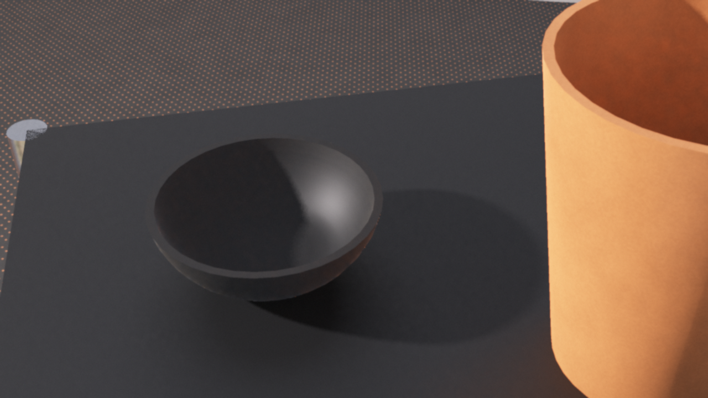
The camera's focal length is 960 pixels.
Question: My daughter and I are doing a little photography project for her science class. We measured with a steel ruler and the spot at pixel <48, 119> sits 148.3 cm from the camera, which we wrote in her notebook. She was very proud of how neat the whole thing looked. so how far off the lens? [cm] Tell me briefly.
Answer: The answer is 148.3 centimeters.

